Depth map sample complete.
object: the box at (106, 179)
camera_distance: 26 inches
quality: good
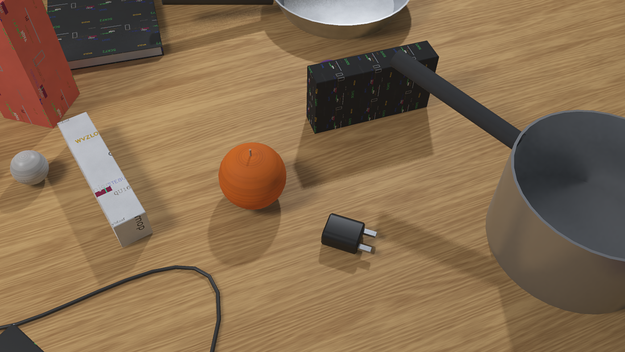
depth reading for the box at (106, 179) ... 26 inches
